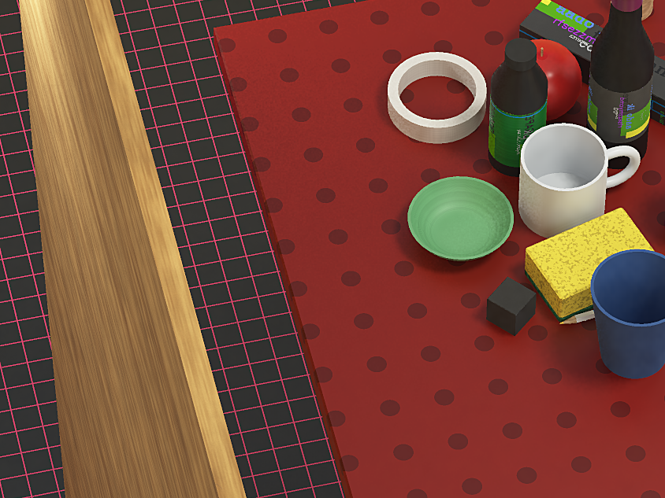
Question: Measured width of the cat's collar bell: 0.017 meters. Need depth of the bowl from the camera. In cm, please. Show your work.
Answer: True size ≈ 10.0 cm
Edges: (407, 218), (513, 218)
Size in pixels = 513 - 407 = 106 px
Focal length ≈ 4400 px
Distance from the camera = focal length * true size / size in pixels = 4400 * 10.0 / 106 = 415.1 cm
